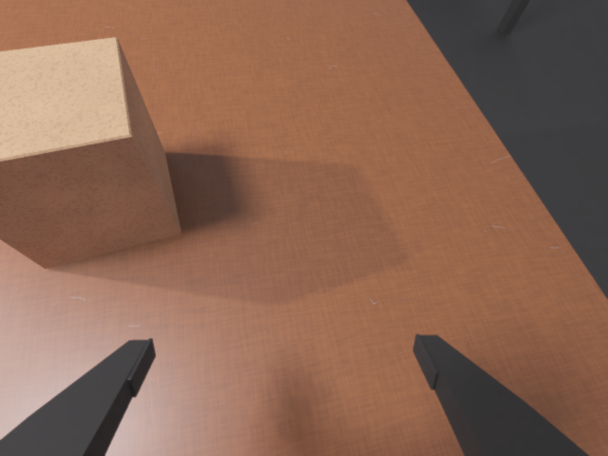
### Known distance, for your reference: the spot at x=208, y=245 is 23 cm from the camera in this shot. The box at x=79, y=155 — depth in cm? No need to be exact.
15

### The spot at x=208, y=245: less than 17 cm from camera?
No.

